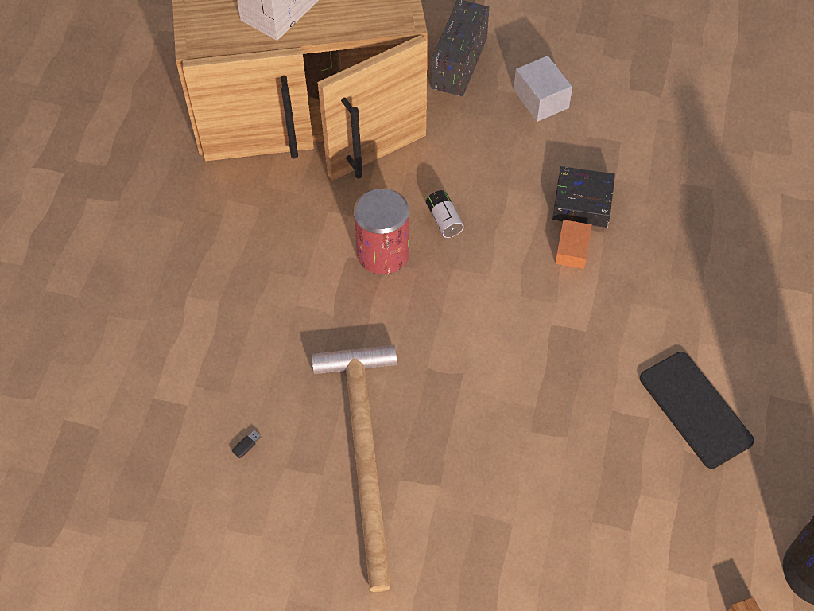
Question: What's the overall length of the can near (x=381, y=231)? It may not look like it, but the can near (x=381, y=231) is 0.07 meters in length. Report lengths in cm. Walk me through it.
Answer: Physical size = 7.0 cm (from the question)
No estimate is needed, so the answer is 7.0 cm.
